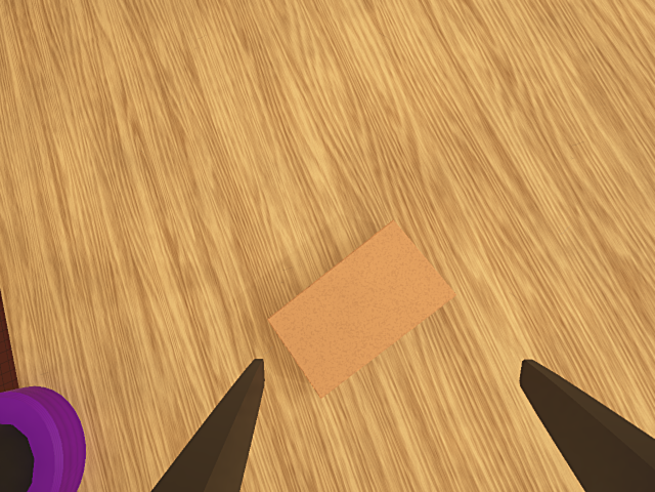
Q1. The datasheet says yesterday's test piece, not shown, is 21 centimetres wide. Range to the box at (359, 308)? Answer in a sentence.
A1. The depth at the box at (359, 308) is 20.2 centimetres.

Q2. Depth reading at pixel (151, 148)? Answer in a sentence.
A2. The distance from the camera to pixel (151, 148) is 27.1 centimetres.

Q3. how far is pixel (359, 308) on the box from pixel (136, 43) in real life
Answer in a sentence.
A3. Taking depth into account, pixel (359, 308) on the box and pixel (136, 43) are 26.9 centimetres apart.

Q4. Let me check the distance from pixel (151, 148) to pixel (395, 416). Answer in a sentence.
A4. Going straight from pixel (151, 148) to pixel (395, 416) covers 24.6 centimetres.

